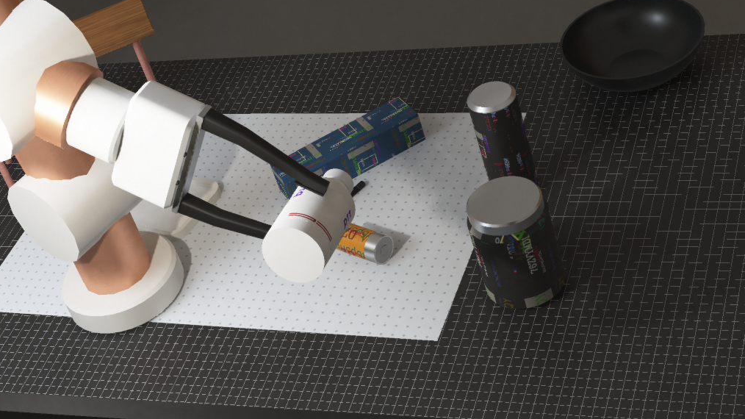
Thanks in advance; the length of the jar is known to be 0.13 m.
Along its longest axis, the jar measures 0.13 m.
